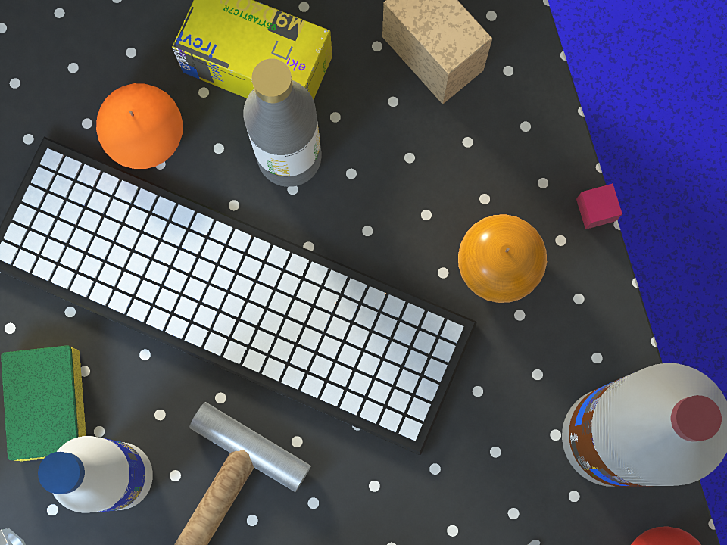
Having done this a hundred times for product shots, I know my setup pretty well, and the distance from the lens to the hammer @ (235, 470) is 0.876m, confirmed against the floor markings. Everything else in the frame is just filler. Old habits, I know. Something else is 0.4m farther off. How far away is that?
1.276m

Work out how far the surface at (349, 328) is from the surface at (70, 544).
0.242m

